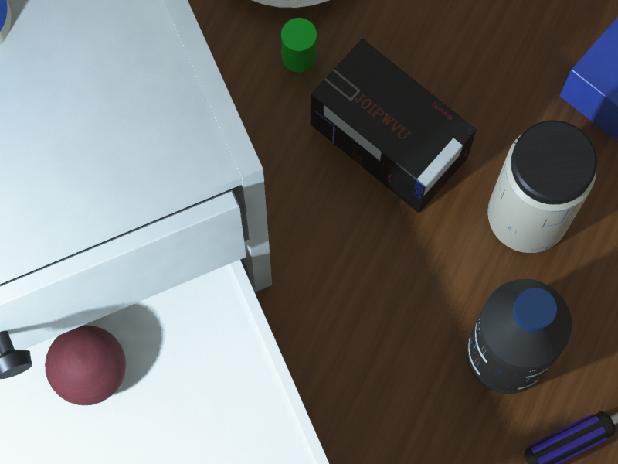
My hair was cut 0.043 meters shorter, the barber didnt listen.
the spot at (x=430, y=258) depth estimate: 1.324 meters
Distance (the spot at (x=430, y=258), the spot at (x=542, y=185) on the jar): 0.168 meters
